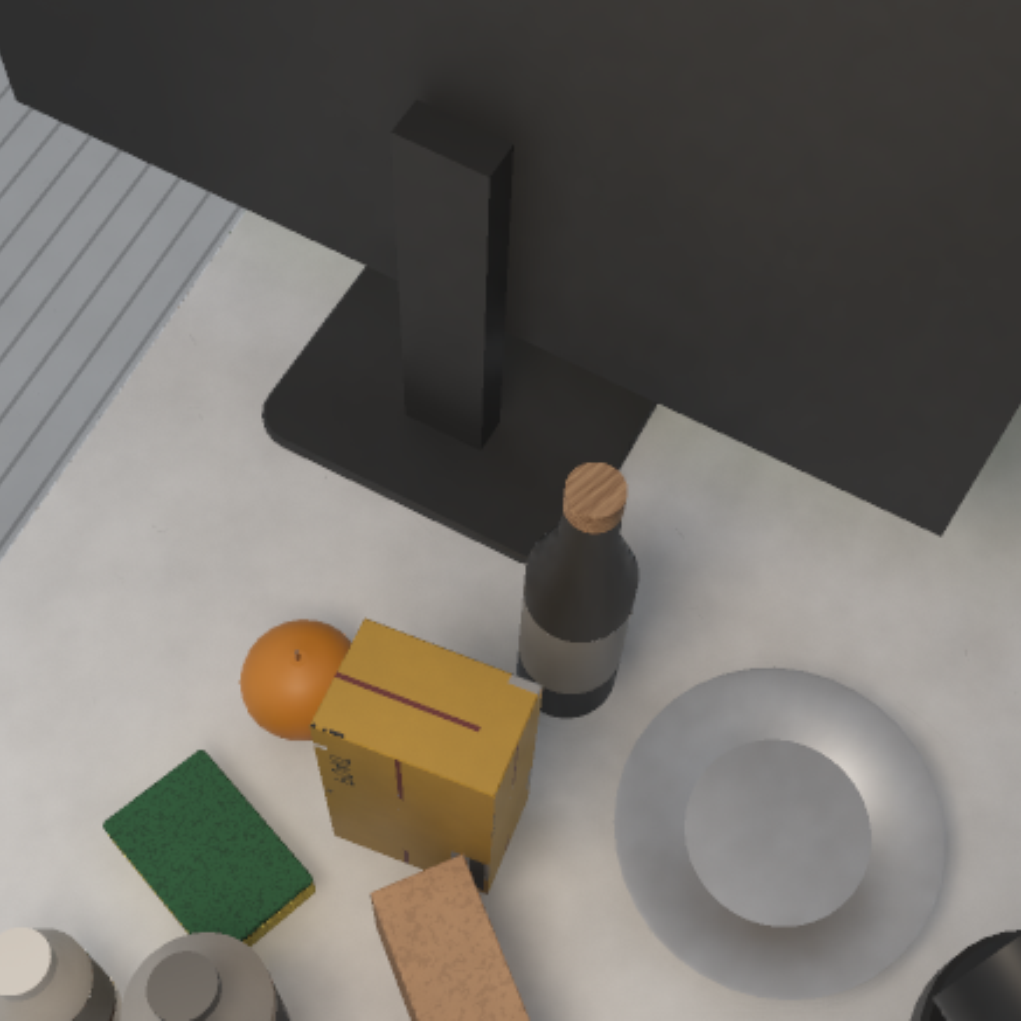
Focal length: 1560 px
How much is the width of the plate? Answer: It's about 19.3 cm across.
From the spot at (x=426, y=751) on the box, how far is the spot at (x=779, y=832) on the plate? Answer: Estimated: 26.5 cm.
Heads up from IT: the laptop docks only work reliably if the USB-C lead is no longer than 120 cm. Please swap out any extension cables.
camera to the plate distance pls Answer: About 90.8 cm.
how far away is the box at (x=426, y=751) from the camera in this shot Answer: Close to 72.3 cm.
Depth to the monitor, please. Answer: 76.1 cm.
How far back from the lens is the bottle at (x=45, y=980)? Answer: I'd estimate 70.5 cm.
